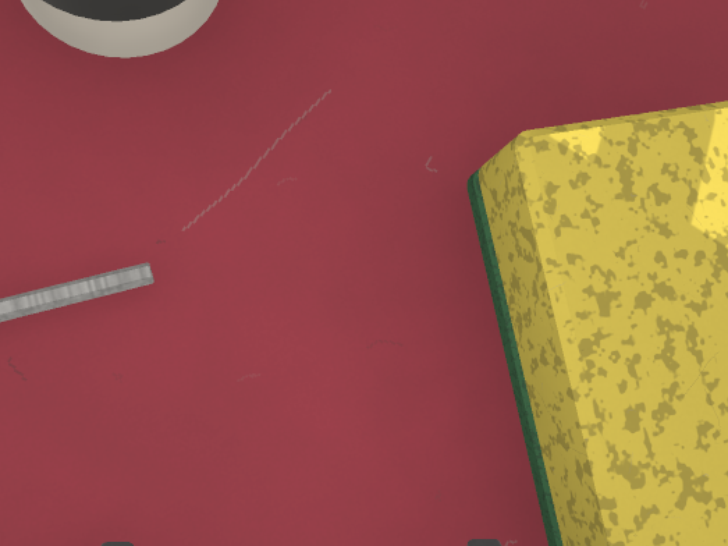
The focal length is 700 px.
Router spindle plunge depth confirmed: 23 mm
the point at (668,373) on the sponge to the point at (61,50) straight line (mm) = 138
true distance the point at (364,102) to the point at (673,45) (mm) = 80
